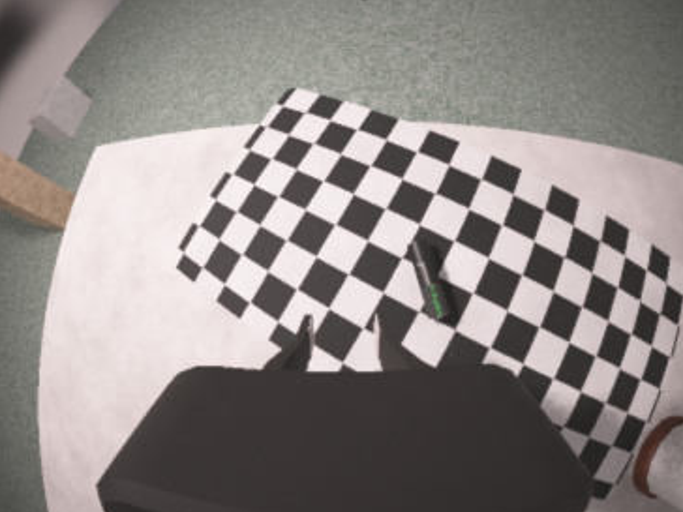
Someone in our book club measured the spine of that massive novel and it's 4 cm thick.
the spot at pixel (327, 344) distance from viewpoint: 26.6 cm
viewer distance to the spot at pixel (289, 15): 164.9 cm
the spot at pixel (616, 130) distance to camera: 103.2 cm
